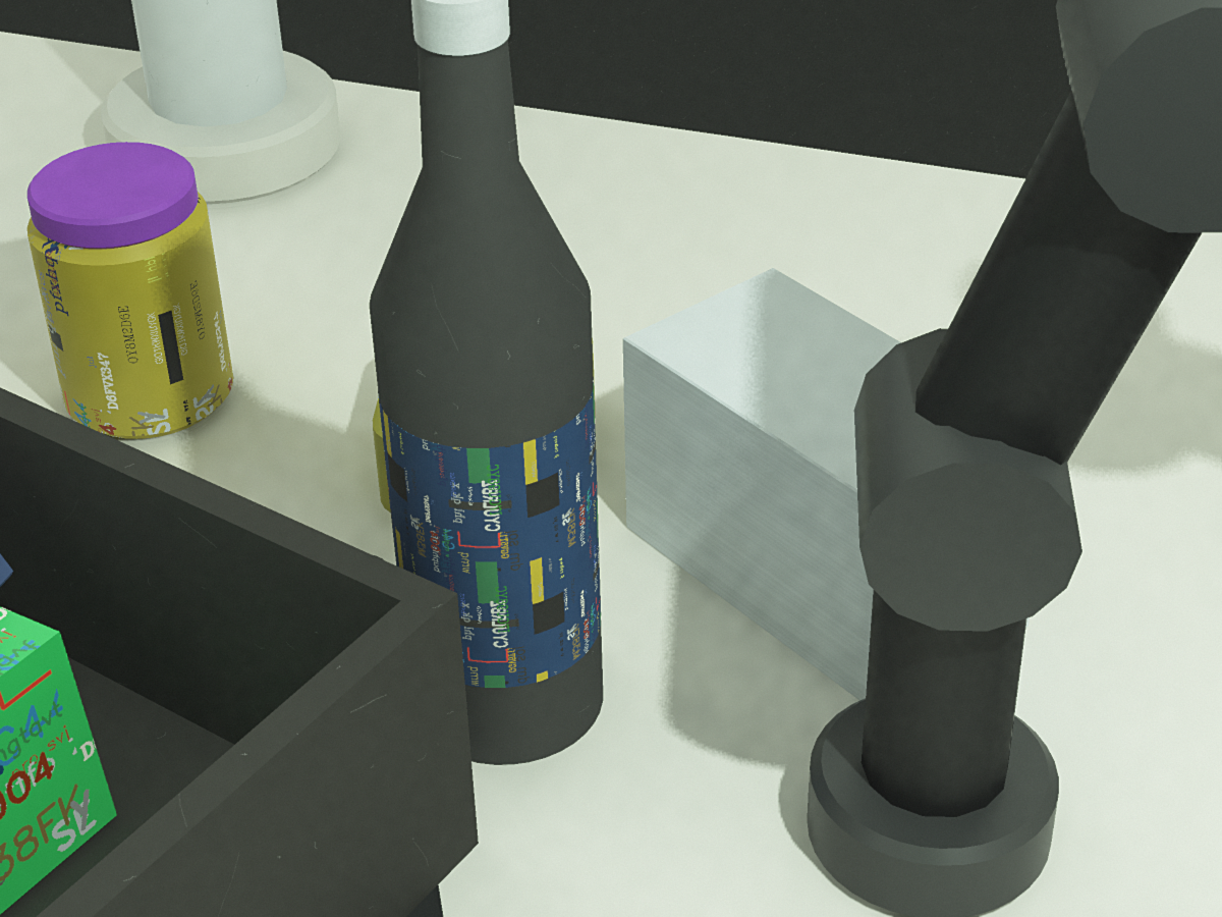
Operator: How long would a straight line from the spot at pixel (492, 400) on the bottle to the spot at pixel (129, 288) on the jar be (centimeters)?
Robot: ~28.5 centimeters
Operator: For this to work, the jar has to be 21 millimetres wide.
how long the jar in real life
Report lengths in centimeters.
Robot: 13.5 centimeters end to end.
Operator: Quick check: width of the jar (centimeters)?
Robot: Around 7.8 centimeters across.
